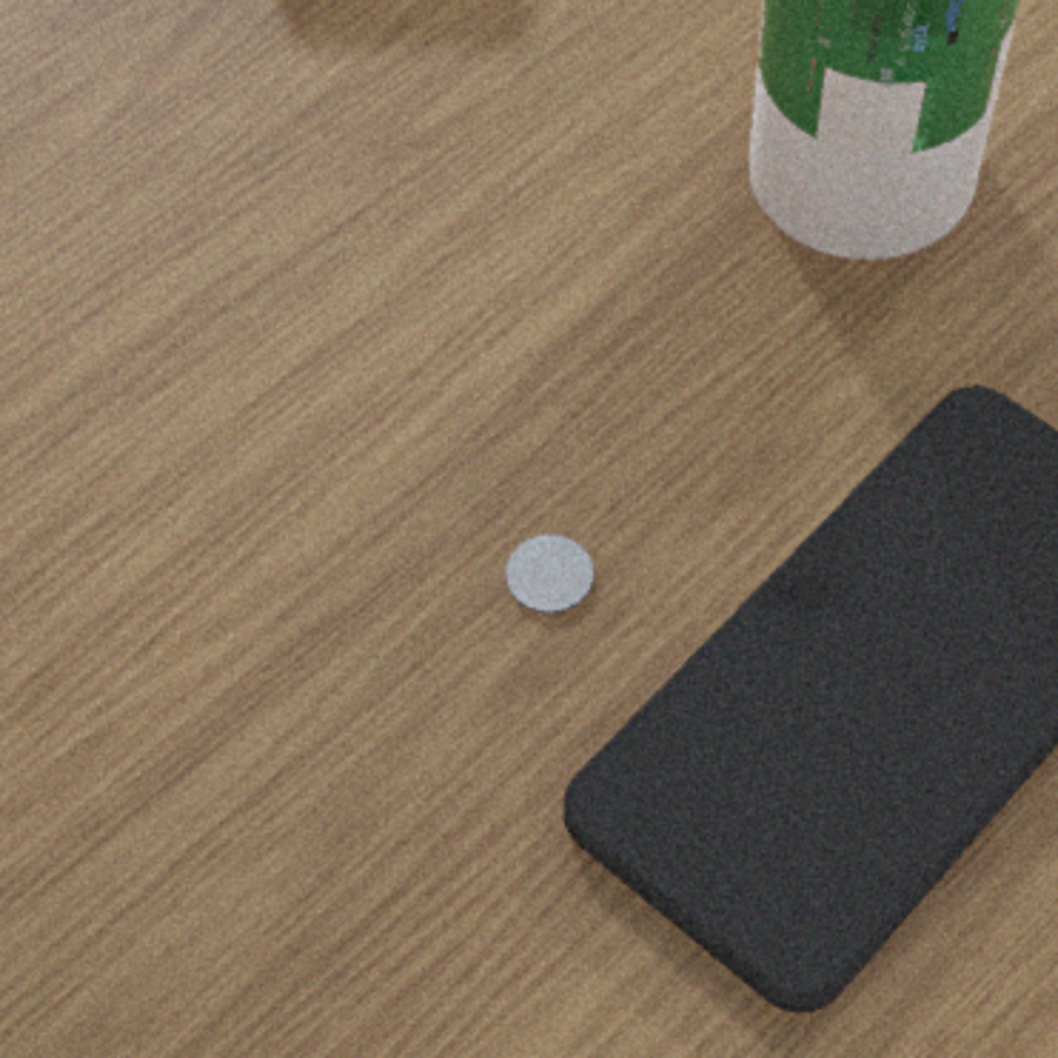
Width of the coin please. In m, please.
0.02

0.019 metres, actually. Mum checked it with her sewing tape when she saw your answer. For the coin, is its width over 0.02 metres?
no

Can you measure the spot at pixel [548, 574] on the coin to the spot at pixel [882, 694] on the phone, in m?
0.079

